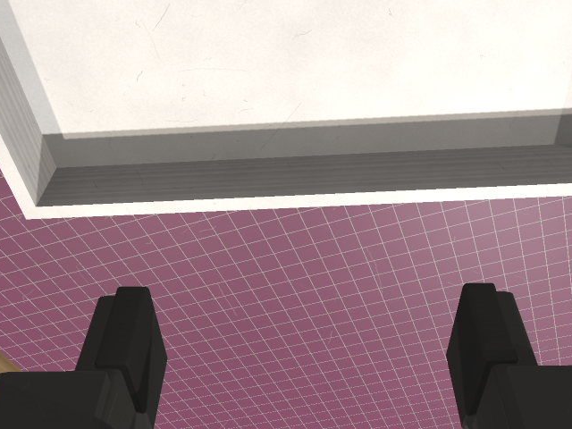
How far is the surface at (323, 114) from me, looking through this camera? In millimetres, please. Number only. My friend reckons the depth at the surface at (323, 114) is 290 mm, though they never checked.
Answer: 238
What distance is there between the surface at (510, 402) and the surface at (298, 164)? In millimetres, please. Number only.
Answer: 160
